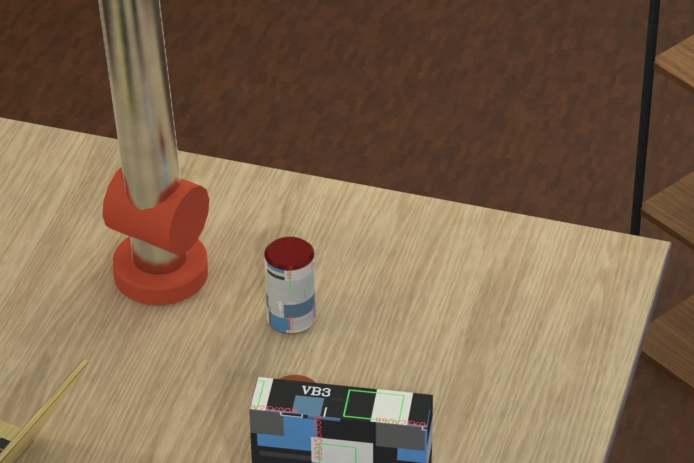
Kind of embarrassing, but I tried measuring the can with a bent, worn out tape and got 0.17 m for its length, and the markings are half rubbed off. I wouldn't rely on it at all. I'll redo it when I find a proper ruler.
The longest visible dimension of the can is 0.13 m.
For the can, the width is 0.06 m.
